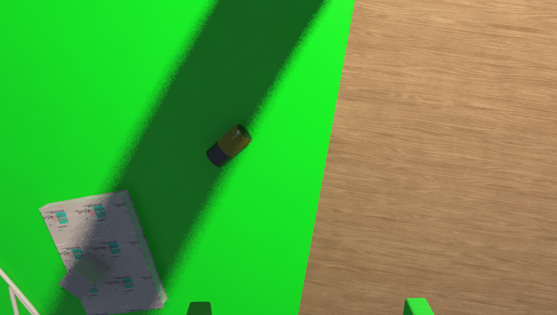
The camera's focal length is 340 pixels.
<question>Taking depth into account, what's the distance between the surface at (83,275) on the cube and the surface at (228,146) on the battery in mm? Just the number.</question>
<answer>249</answer>
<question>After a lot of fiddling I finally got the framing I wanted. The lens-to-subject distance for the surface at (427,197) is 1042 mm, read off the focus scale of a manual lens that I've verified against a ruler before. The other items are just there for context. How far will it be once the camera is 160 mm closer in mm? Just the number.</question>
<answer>882</answer>
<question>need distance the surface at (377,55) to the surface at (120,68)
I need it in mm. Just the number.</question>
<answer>729</answer>
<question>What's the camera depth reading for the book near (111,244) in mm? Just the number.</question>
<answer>446</answer>
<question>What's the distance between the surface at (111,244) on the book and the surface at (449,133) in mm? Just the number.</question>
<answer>908</answer>
